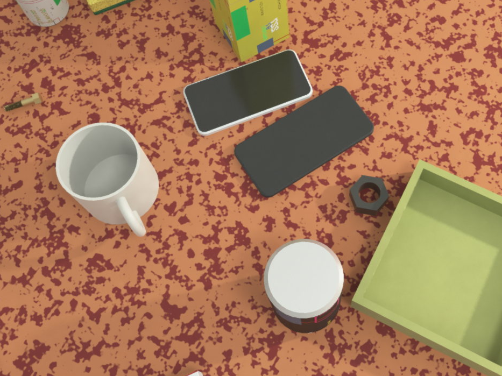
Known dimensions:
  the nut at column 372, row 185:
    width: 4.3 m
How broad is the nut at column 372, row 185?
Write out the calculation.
4.3 m can't be right, so I'll go by the picture.
Distance from the camera ≈ 73.5 cm
Edges: (350, 192), (388, 198)
Apparent span = sqrt((388 - 350)^2 + (198 - 192)^2) = 38 px
Focal length ≈ 660 px
Physical span = distance from the camera * apparent span / focal length = 73.5 * 38 / 660 = 4.2 cm
